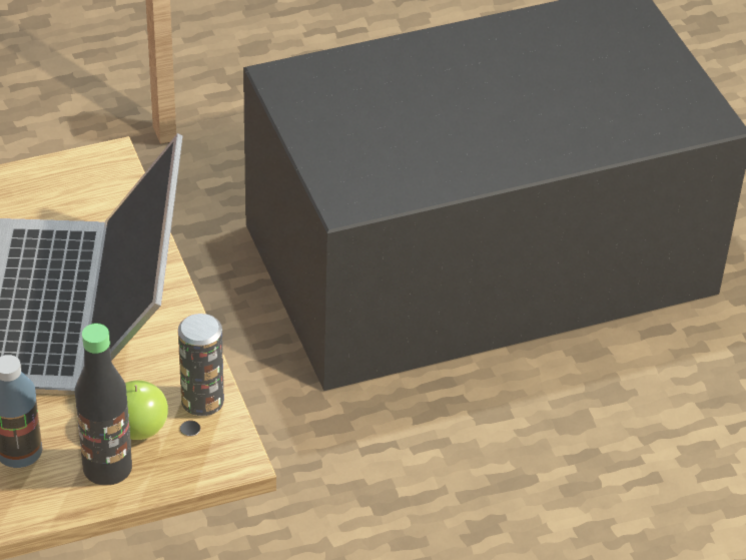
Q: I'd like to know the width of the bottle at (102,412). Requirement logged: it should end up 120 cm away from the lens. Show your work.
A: Depth ≈ 246.8 cm
Edges: (76, 406), (127, 402)
Size in pixels = √((127 − 76)² + (406 − 402)²) = 51 px
Focal length ≈ 2130 px
True size = depth × size in pixels / focal length = 246.8 × 51 / 2130 = 5.9 cm
